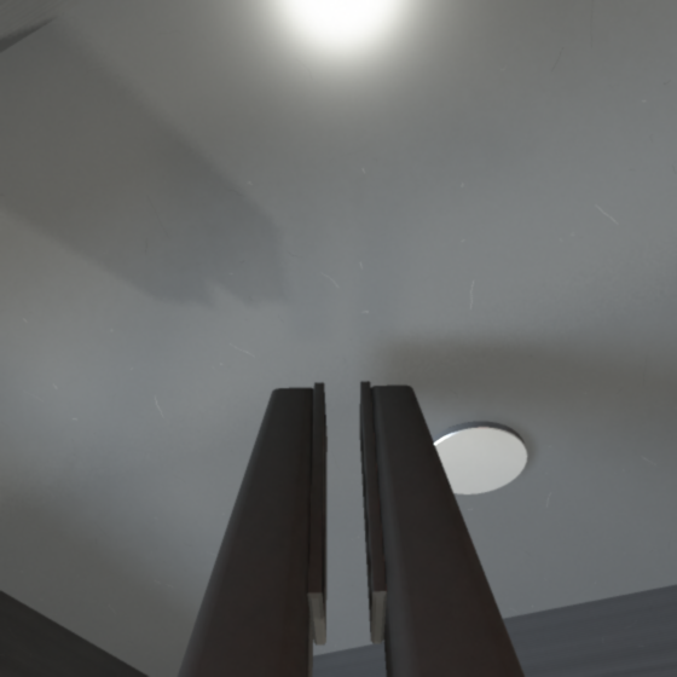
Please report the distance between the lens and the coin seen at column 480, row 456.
11 centimetres.
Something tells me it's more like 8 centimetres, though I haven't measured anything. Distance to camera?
11 centimetres.
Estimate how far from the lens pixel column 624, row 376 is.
10 centimetres.
